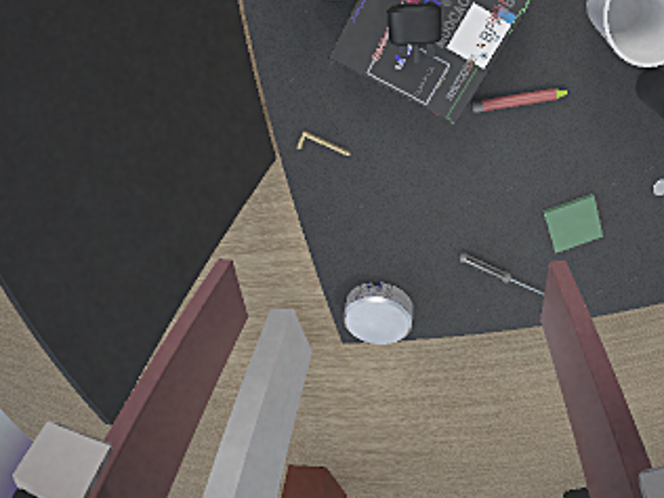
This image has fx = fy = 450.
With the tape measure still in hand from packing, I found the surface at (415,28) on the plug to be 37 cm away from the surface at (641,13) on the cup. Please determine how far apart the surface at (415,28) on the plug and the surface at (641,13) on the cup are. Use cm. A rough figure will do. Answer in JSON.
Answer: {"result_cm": 37}
